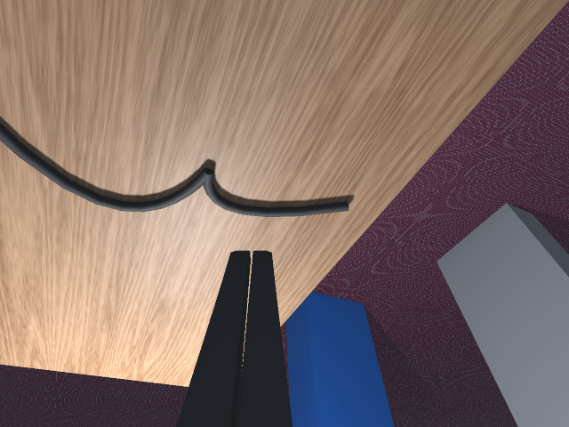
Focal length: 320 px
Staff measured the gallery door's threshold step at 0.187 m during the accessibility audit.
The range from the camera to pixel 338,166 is 0.21 m.
